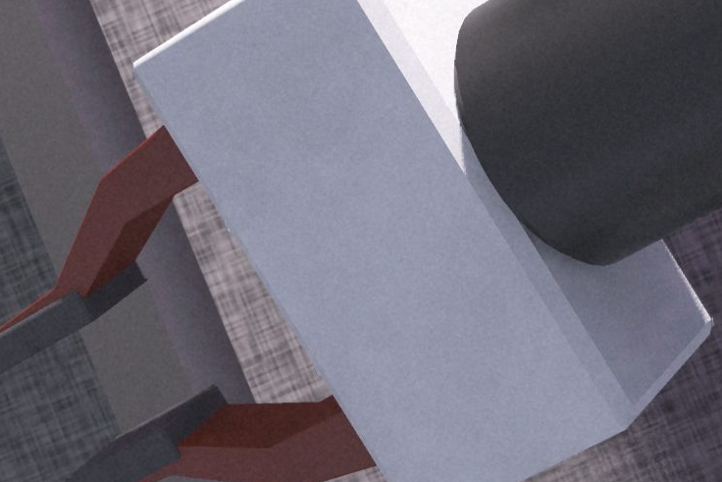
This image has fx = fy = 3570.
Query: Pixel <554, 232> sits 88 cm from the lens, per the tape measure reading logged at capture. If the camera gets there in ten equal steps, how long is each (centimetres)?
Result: 8.8 cm
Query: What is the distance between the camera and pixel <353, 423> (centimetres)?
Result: Approximately 92 cm
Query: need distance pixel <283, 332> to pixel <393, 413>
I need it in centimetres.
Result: Approximately 133.8 cm
